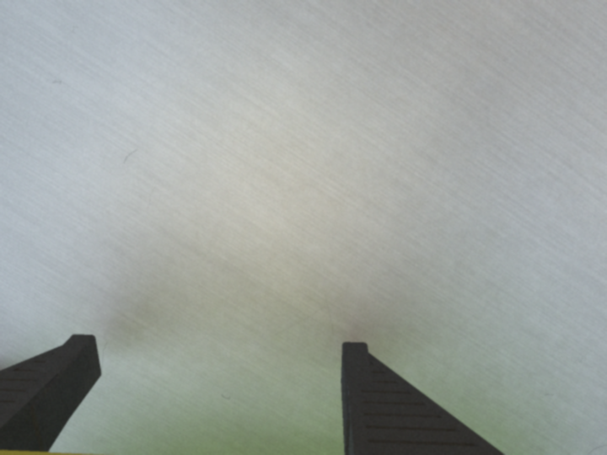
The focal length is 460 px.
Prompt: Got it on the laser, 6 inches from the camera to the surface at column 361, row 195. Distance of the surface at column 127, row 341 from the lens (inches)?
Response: 7.1

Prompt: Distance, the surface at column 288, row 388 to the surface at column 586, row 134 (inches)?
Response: 5.4

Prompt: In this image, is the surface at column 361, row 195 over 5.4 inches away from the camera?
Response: yes

